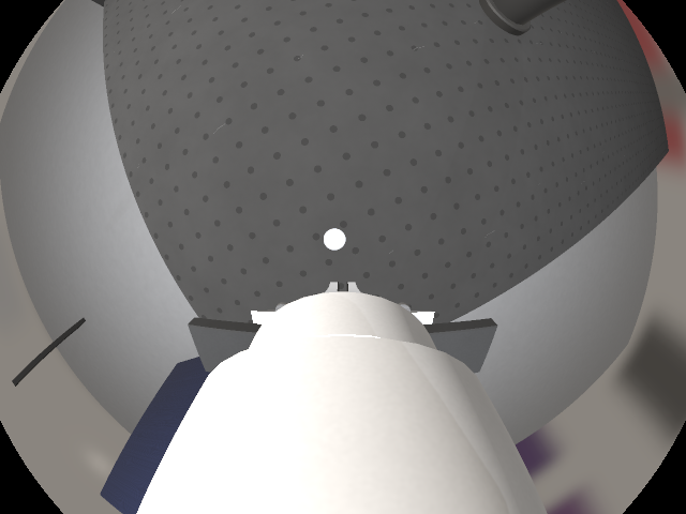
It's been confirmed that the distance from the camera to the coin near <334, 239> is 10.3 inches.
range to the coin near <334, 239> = 10.3 inches
